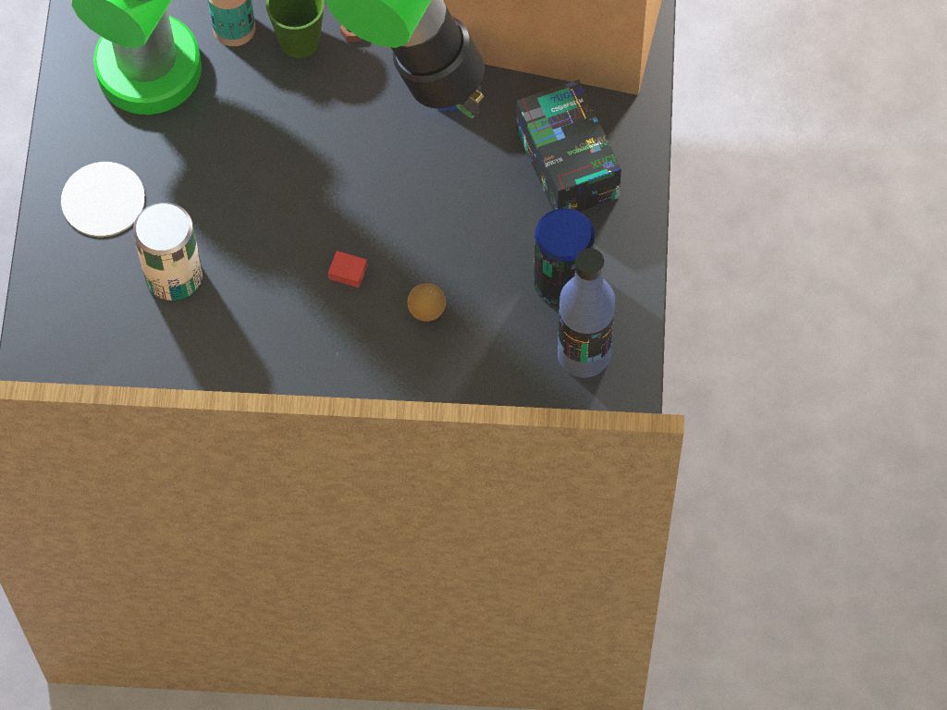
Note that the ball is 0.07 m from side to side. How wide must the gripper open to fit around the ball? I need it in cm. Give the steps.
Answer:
Actual size: about 7.0 cm, as given
So the width is 7.0 cm.
